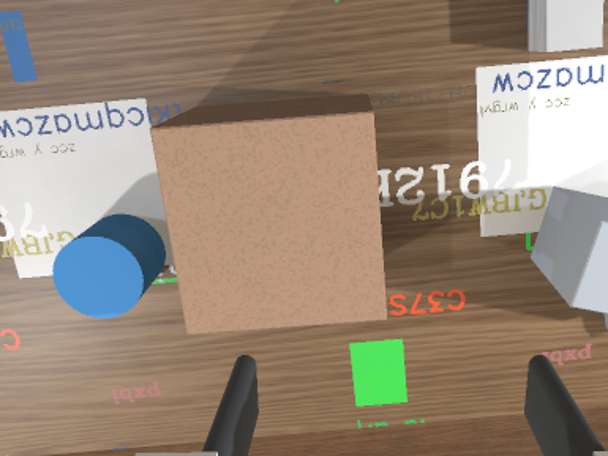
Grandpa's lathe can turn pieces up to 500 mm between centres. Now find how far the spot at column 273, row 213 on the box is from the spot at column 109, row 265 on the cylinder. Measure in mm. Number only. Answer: 102
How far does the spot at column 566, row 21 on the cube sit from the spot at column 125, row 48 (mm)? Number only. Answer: 216
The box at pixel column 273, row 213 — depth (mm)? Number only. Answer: 226
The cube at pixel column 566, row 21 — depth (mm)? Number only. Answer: 226
